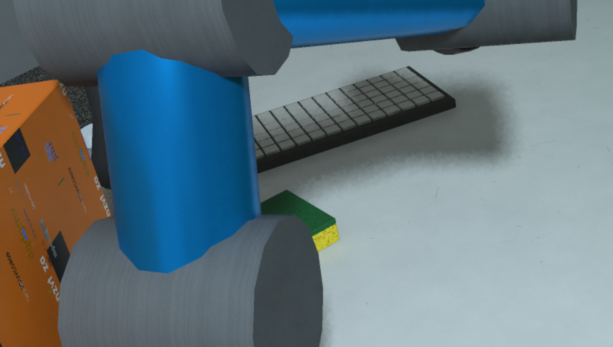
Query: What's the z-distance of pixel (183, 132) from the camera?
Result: 15.4 inches
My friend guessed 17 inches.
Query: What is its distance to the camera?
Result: 15.4 inches
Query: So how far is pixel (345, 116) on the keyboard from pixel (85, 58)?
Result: 25.6 inches
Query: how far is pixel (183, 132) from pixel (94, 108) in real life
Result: 14.7 inches
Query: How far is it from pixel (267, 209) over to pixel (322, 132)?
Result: 7 inches
